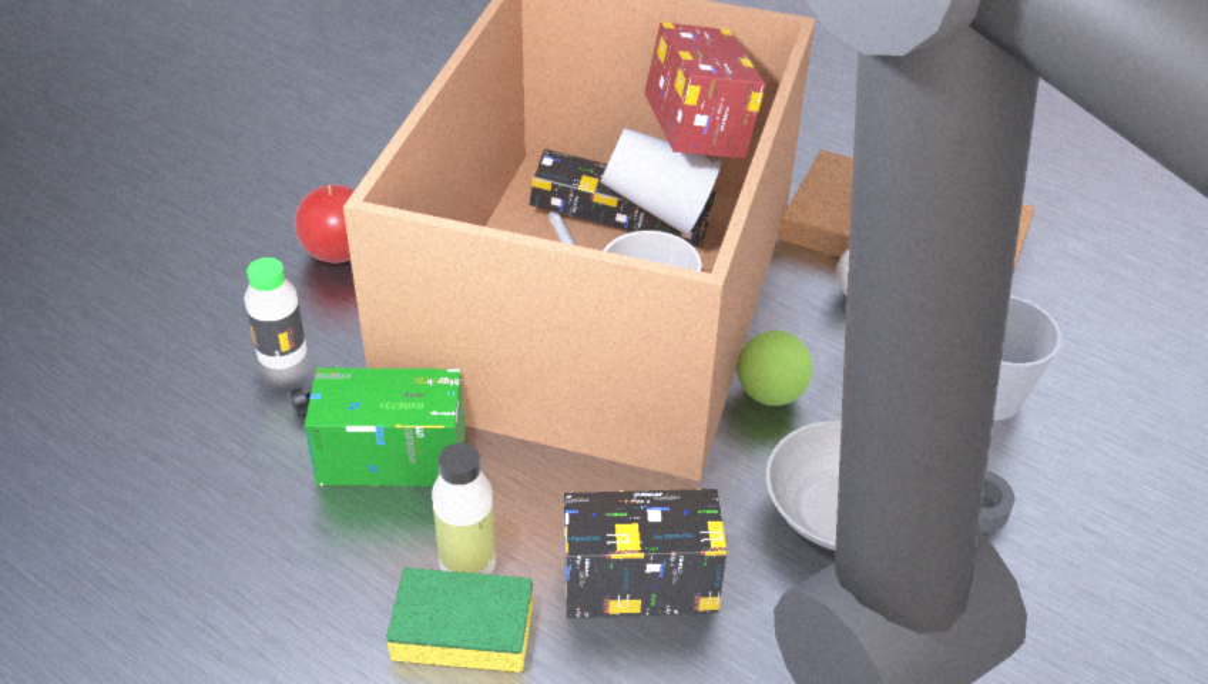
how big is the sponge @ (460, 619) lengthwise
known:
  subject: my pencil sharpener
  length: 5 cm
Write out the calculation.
Depth ≈ 96.6 cm
Endpoints: (393, 613), (529, 625)
Span in pixels = sqrt((529 - 393)^2 + (625 - 613)^2) = 137 px
Focal length ≈ 1310 px
Physical span = depth * span in pixels / focal length = 96.6 * 137 / 1310 = 10.1 cm
